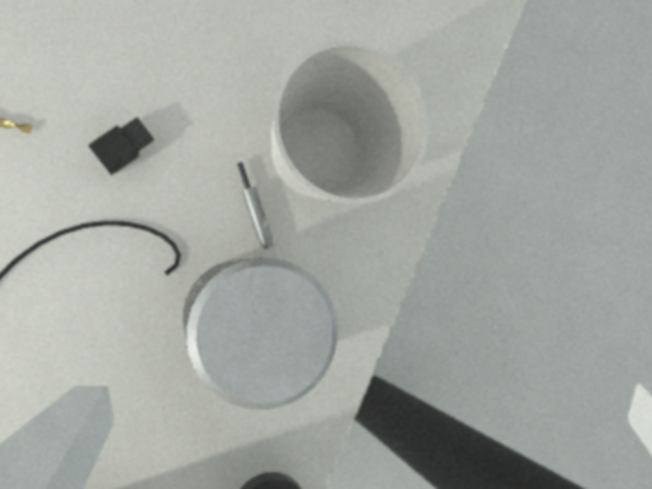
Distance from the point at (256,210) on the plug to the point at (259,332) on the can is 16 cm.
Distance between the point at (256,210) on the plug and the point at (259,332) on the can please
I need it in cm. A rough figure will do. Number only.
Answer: 16
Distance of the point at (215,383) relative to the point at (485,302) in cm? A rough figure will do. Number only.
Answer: 122
